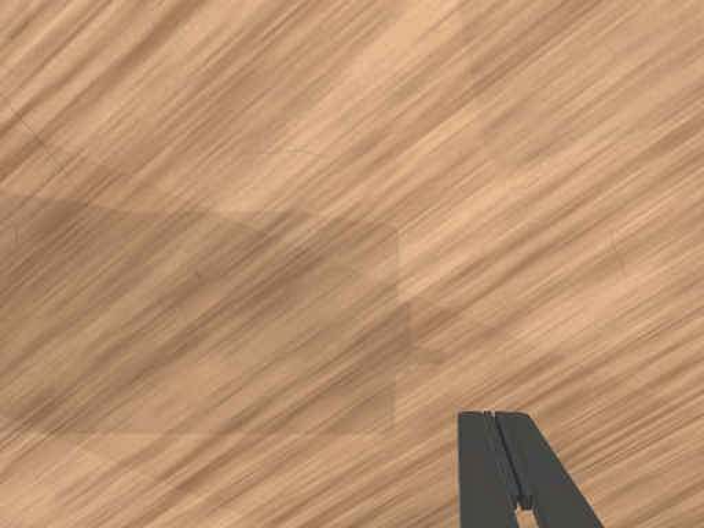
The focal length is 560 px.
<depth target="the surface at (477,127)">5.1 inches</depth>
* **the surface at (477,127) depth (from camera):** 5.1 inches
